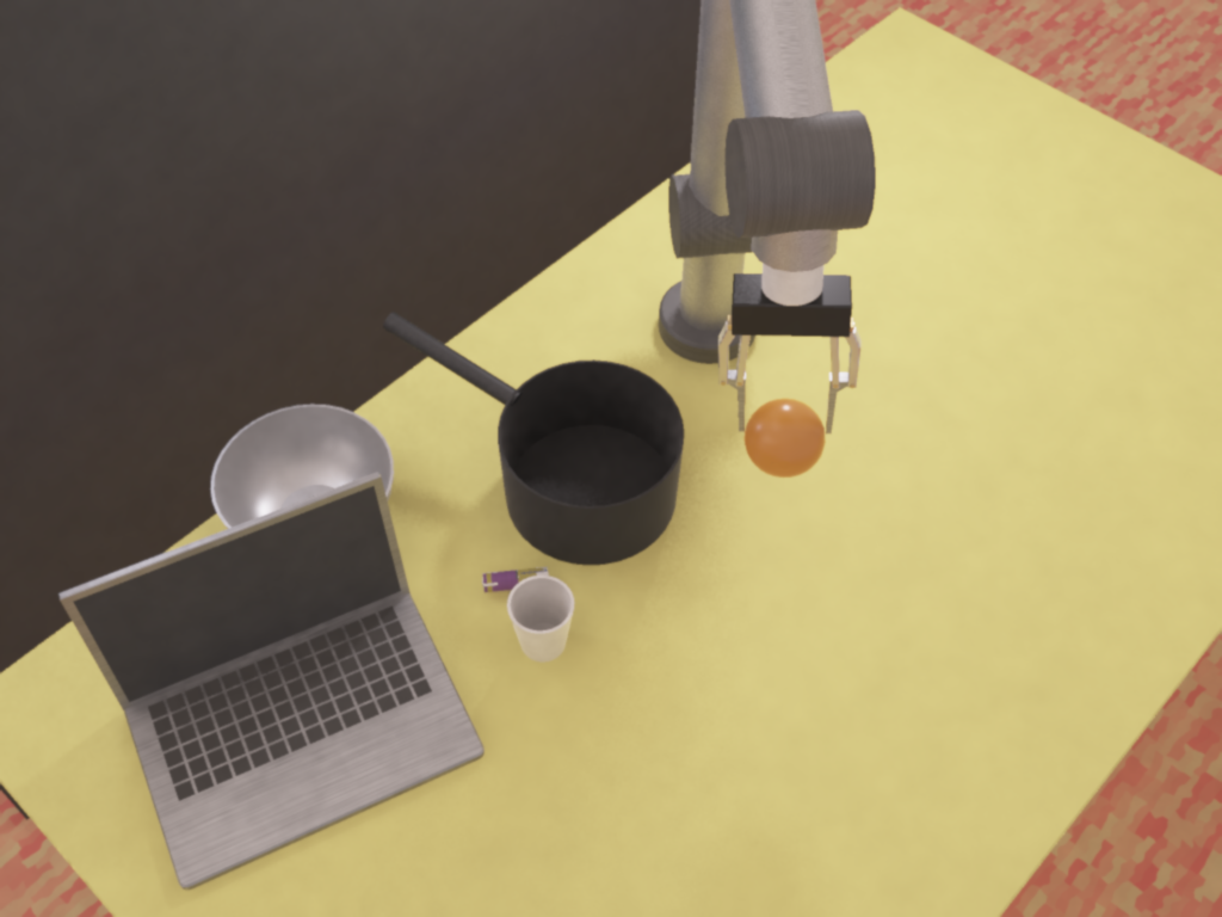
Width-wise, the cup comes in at 6cm.
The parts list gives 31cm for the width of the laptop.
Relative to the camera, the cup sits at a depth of 146cm.
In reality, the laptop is 31cm wide.
